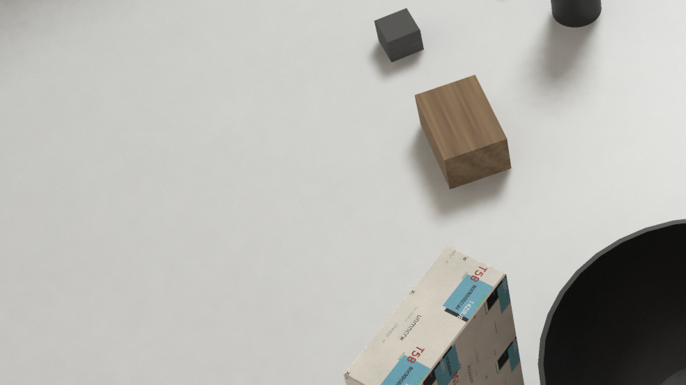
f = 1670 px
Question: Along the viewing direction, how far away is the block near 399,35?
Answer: about 117.1 cm

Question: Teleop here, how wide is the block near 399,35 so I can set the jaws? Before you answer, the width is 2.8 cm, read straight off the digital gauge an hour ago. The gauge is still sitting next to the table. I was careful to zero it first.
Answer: 2.8 cm

